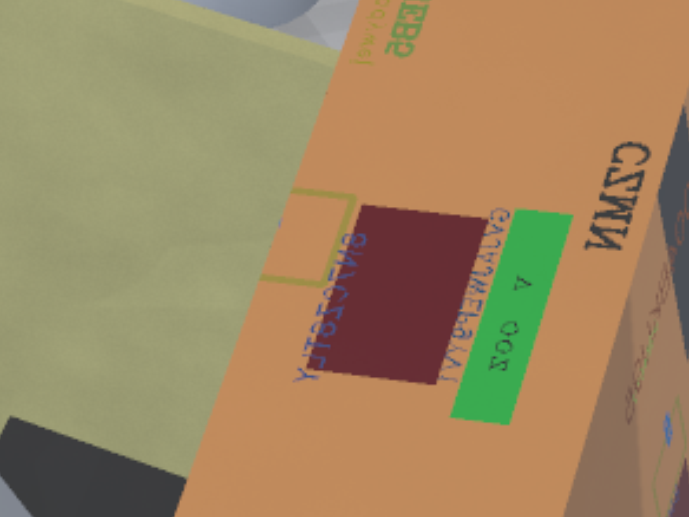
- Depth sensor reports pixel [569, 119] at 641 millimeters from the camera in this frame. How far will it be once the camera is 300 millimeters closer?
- That would be 341 millimeters.
